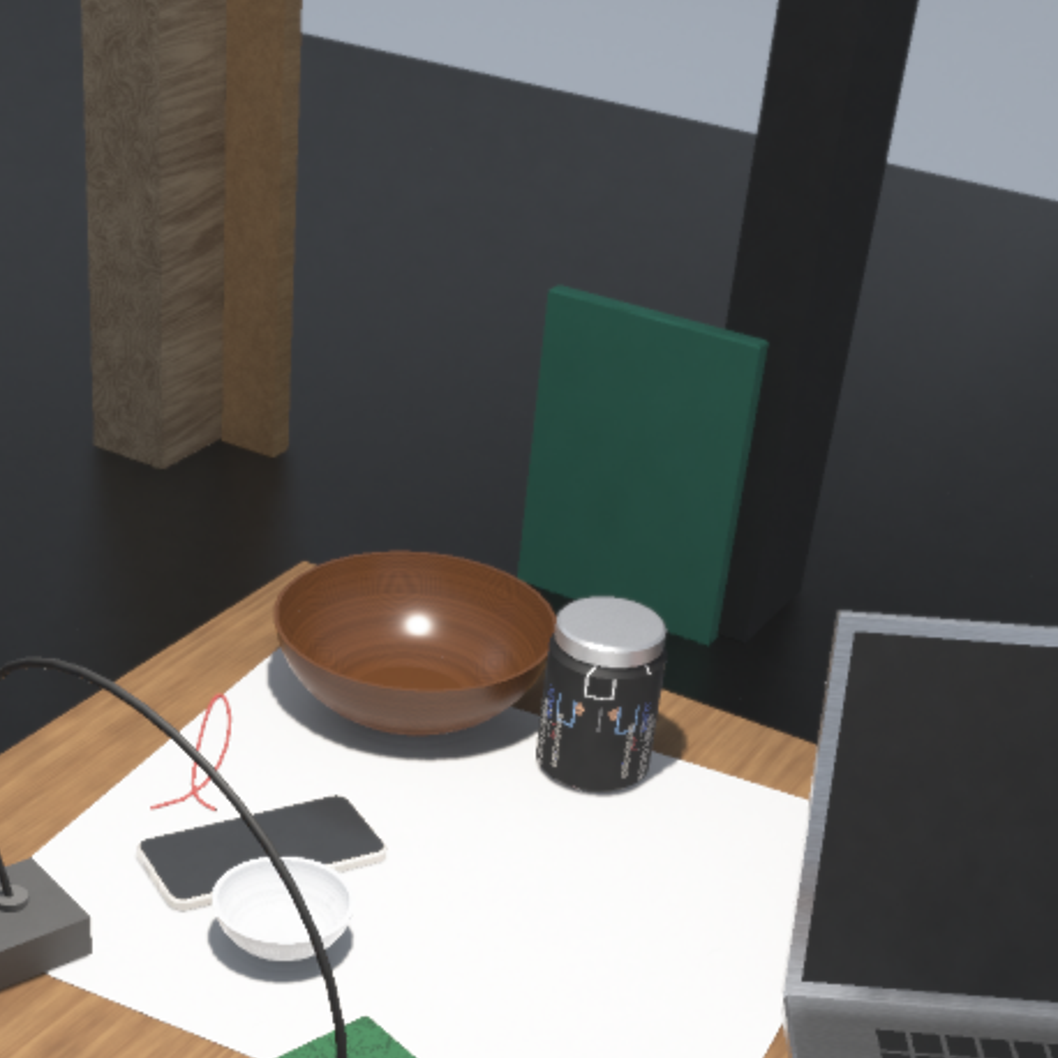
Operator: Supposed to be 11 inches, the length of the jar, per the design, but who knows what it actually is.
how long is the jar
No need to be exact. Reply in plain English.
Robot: It comes to about 5 inches.
